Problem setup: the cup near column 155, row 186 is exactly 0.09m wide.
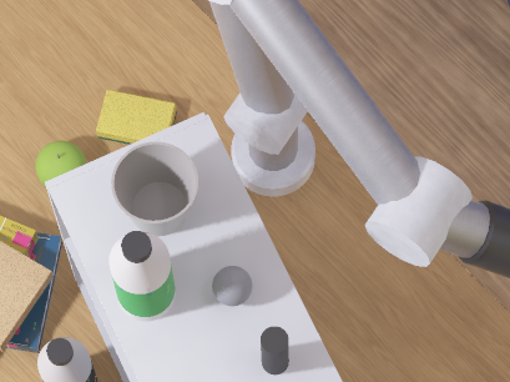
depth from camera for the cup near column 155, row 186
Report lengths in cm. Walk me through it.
True span ≈ 9.0 cm (as stated)
Endpoints: (112, 173), (194, 200)
Span in pixels = sqrt((194 - 112)^2 + (200 - 173)^2) = 86 px
Focal length ≈ 2130 px
Distance from the camera = focal length * true span / span in pixels = 2130 * 9.0 / 86 = 222.9 cm
